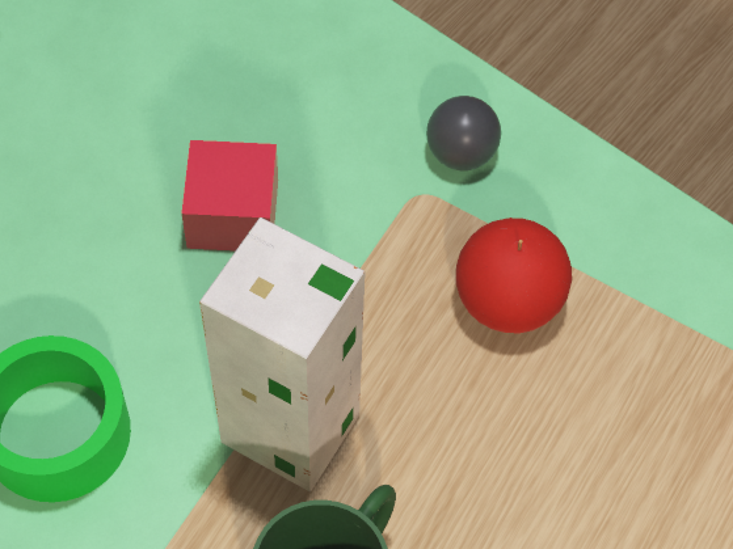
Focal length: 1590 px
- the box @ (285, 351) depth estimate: 87.6 cm.
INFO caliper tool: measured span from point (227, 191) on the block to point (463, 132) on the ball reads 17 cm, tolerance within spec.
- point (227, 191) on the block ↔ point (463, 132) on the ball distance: 17 cm.
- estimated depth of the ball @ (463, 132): 111.2 cm.
